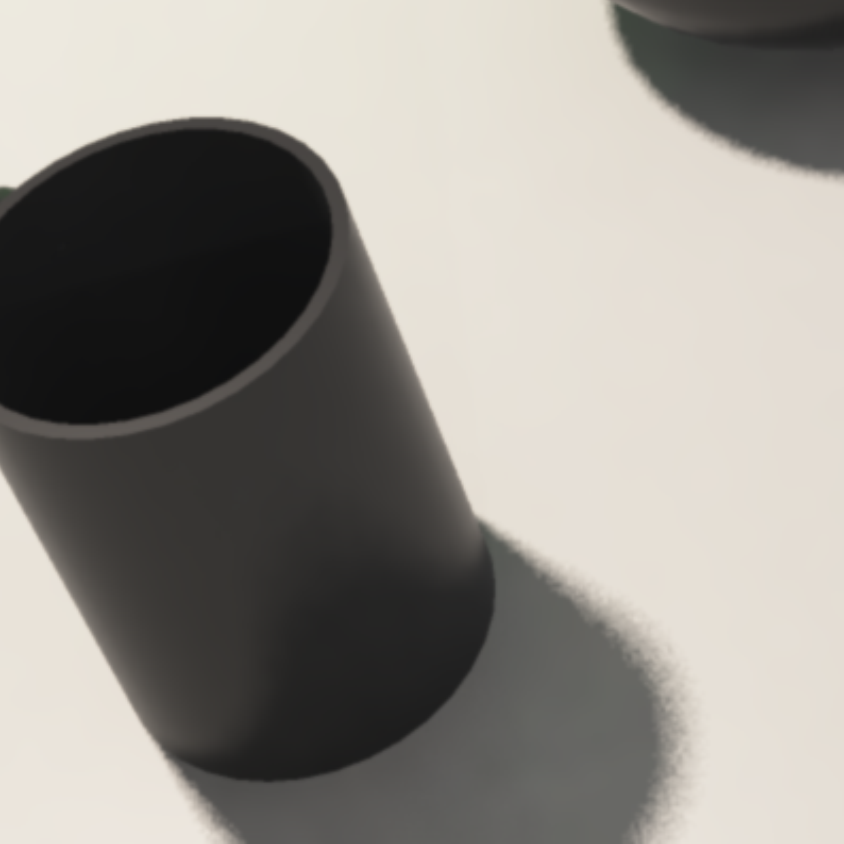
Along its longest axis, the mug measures 12 cm.
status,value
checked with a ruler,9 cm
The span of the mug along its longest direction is 9 cm.
